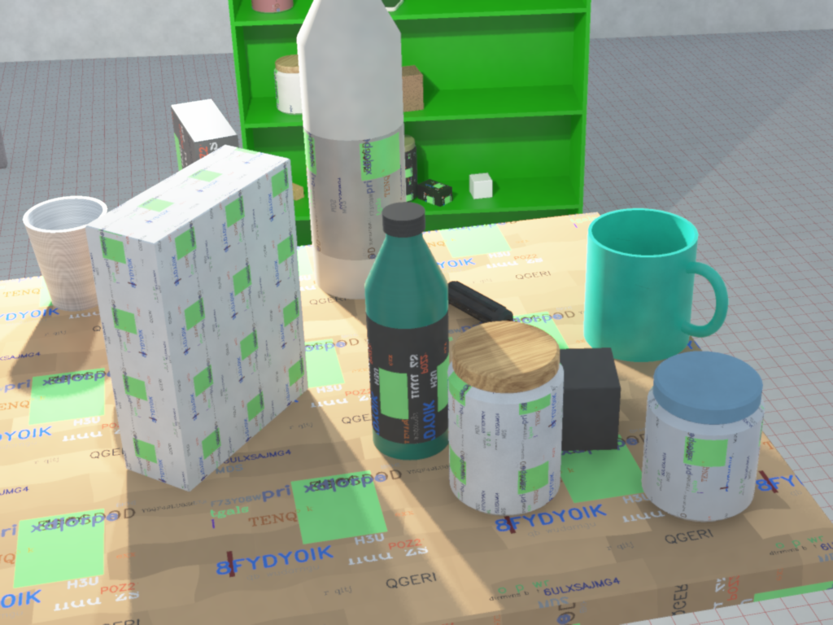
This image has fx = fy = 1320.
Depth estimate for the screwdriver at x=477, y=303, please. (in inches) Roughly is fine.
45 in.

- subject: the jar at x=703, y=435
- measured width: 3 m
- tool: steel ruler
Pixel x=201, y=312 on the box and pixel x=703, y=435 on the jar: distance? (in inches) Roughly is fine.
14 in.

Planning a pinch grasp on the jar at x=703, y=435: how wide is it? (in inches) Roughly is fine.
It looks closer to 3 in, so I'd double-check that 3 m.

